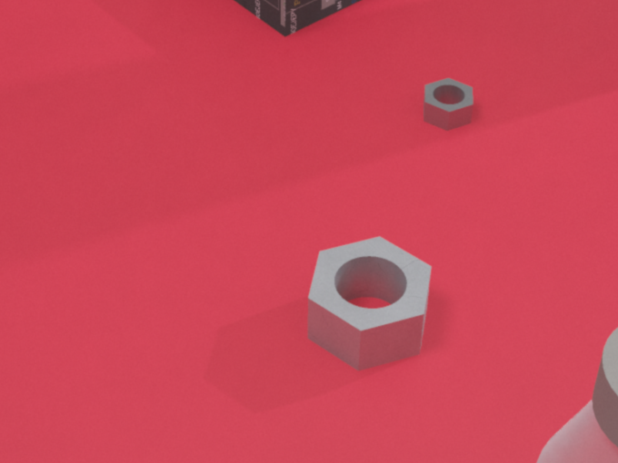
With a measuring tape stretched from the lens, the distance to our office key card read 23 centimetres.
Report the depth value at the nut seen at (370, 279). Approximately 46.3 centimetres.
